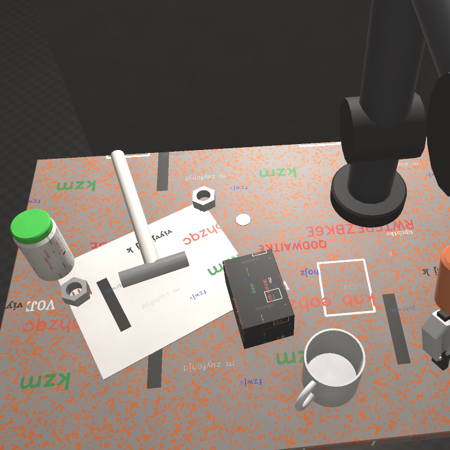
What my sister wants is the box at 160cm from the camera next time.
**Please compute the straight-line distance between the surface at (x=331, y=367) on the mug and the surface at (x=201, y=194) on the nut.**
about 39.4cm

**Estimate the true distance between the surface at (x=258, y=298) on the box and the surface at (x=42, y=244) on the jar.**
about 33.3cm

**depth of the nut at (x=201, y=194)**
about 102cm

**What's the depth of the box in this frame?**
about 83.2cm

